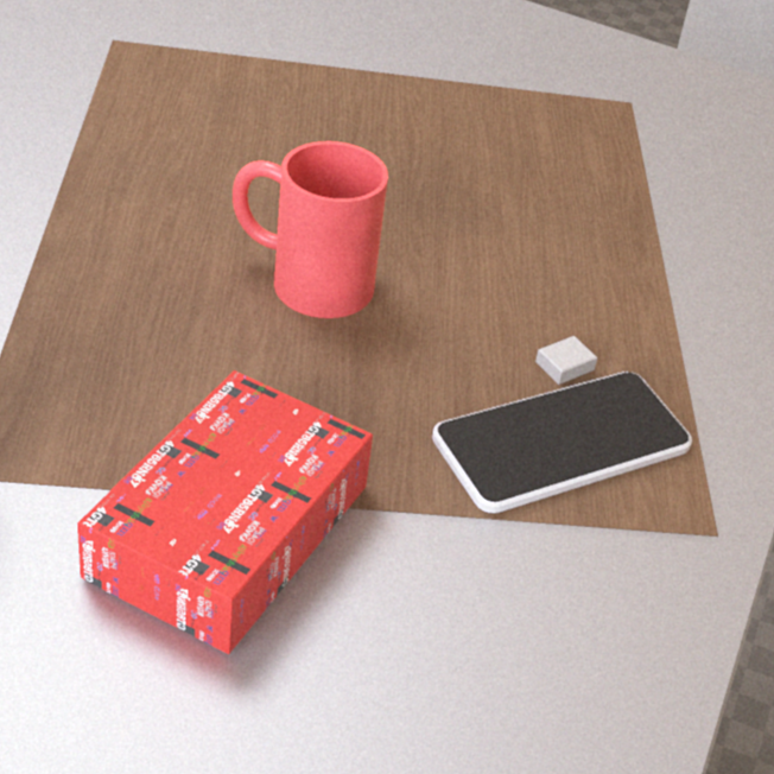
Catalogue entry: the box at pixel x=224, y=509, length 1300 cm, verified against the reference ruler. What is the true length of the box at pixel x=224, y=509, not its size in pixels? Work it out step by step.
1300 cm can't be right, so I'll go by the picture.
Distance ≈ 75.7 cm
Edges: (137, 607), (304, 403)
Size in pixels = √((304 - 137)² + (607 - 403)²) = 264 px
Focal length ≈ 1400 px
Actual size = distance × size in pixels / focal length = 75.7 × 264 / 1400 = 14.3 cm
